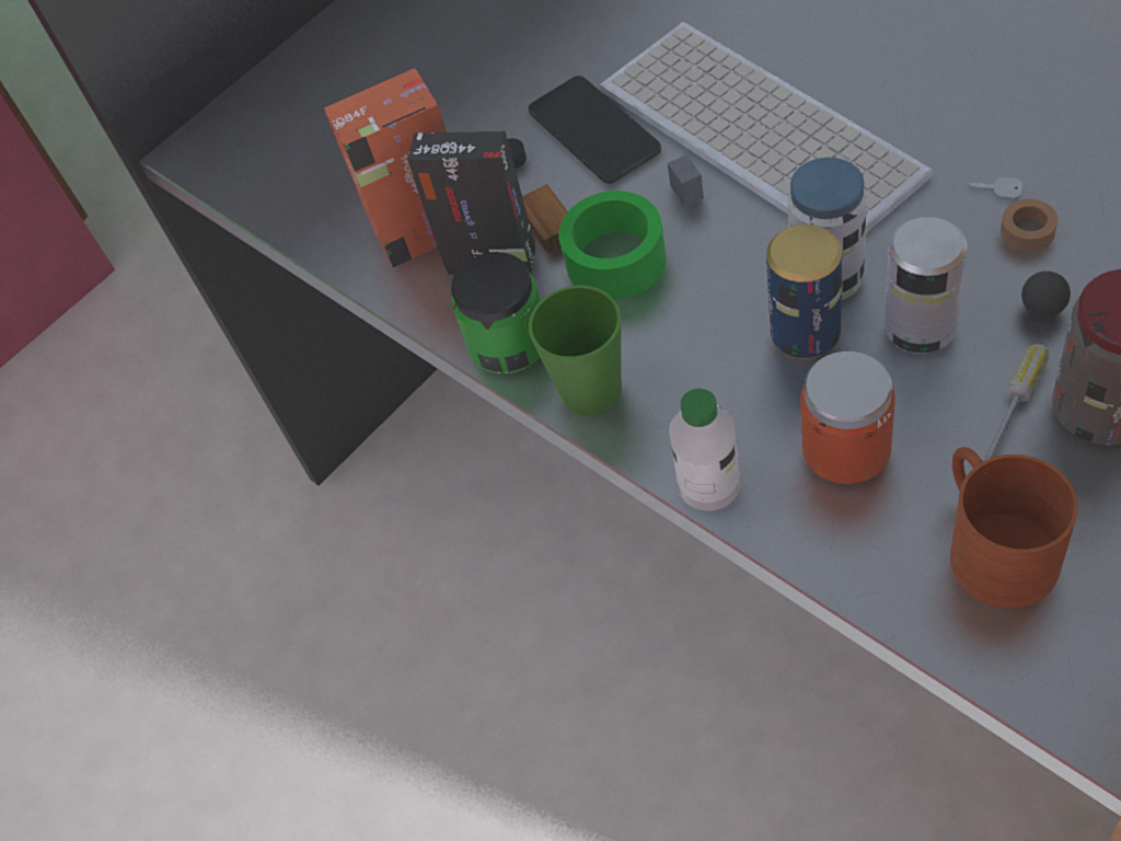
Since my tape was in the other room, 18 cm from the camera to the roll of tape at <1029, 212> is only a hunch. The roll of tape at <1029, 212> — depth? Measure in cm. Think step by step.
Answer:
Actual size ~ 5.1 cm
Edge pixels: (1001, 225), (1056, 225)
Size in the image = 1056 - 1001 = 55 px
Focal length ~ 1380 px
Distance = focal length * actual size / size in the image = 1380 * 5.1 / 55 = 128.0 cm
